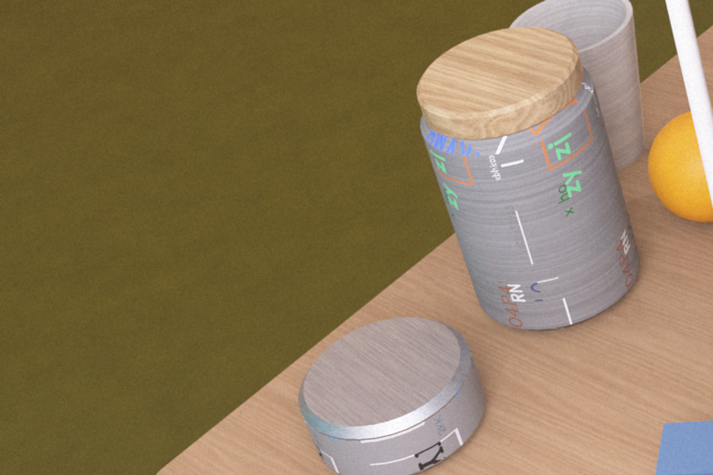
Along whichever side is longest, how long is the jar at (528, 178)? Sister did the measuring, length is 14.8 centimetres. It's 14.8 centimetres long.
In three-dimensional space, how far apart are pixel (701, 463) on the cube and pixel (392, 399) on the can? I get 15.4 centimetres.
